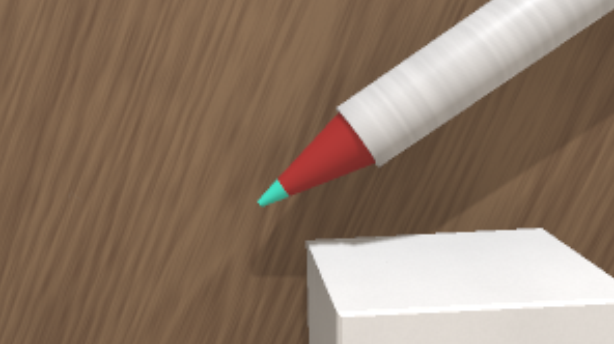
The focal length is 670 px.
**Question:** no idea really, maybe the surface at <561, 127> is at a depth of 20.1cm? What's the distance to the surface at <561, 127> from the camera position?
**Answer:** The depth is 18.1cm.

